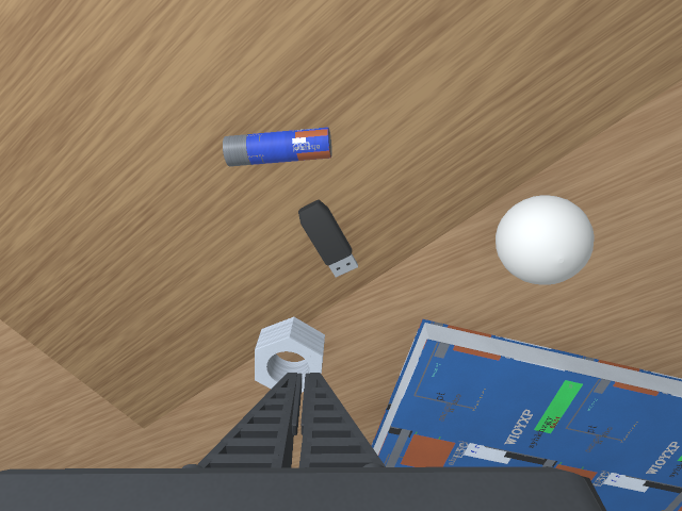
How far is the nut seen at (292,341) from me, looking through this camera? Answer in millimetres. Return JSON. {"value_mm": 245}
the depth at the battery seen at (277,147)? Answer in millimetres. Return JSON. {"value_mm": 203}
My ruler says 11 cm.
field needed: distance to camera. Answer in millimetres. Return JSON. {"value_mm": 110}
